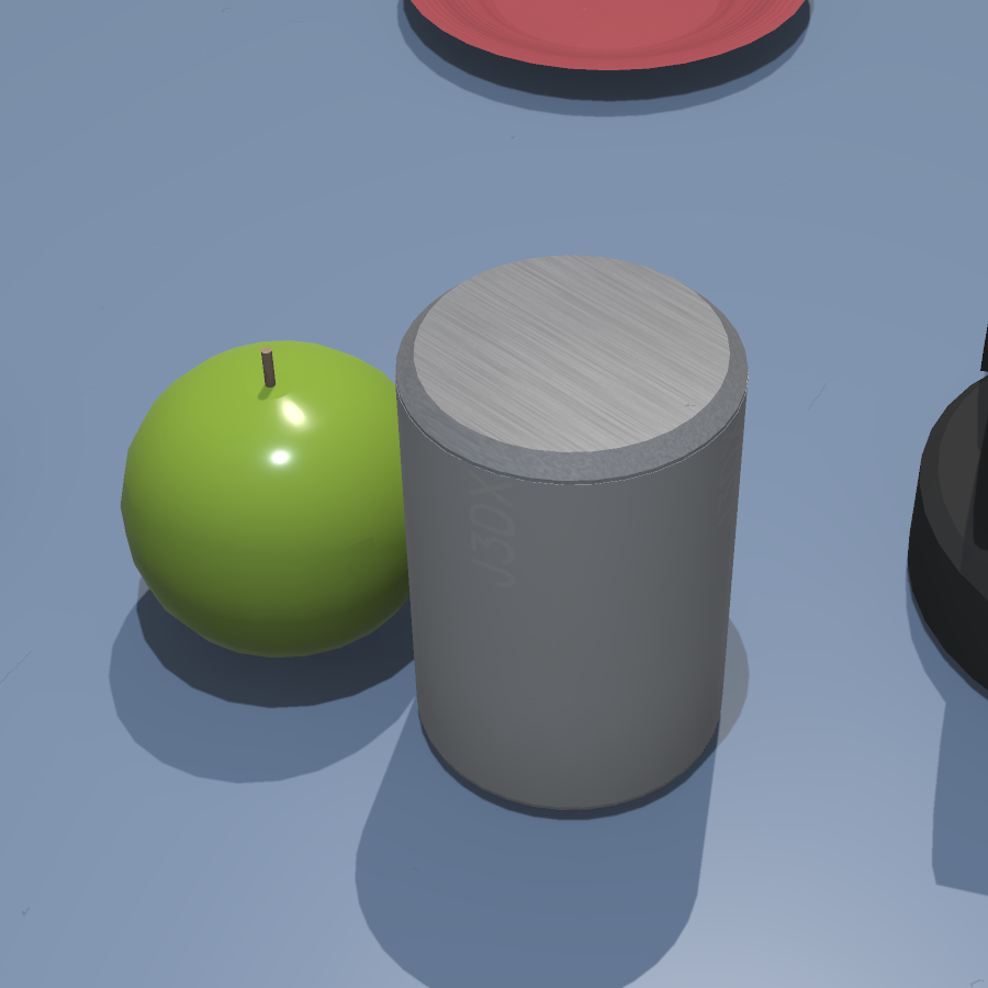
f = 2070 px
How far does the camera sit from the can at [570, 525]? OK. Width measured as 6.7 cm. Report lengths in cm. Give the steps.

True span = 6.7 cm (as stated)
Endpoints: (405, 519), (733, 545)
Span in pixels = √((733 − 405)² + (545 − 519)²) = 329 px
Depth = focal length × true span / span in pixels = 2070 × 6.7 / 329 = 42.2 cm
